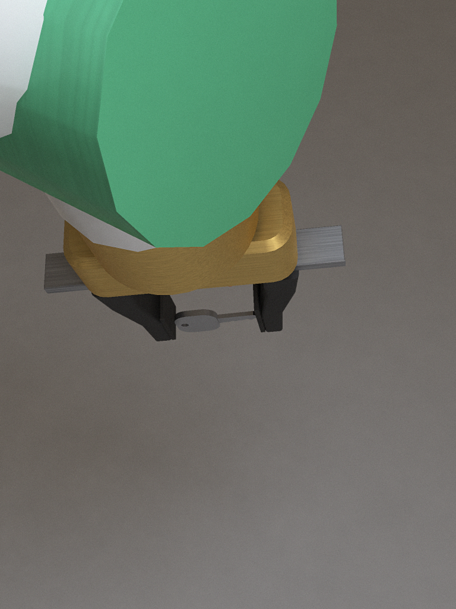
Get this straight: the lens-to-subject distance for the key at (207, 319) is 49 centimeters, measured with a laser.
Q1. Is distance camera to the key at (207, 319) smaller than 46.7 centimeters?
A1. No

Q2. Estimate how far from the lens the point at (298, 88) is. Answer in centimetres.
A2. Around 26.9 centimeters

